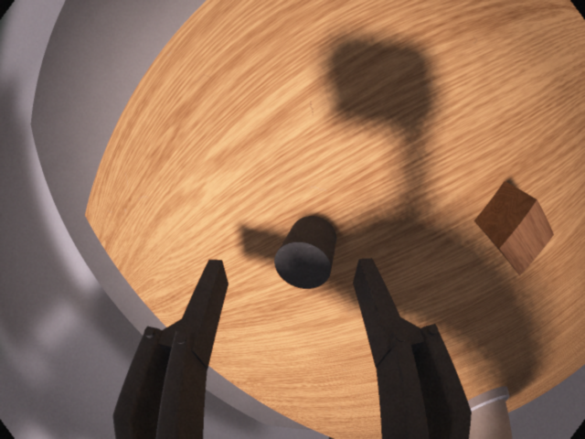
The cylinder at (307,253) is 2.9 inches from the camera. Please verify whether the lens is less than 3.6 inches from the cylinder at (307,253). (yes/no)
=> yes
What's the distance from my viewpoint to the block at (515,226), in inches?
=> The range from the camera to the block at (515,226) is 1.9 inches.
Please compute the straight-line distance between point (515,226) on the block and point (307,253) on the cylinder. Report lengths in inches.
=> Point (515,226) on the block and point (307,253) on the cylinder are 3 inches apart.
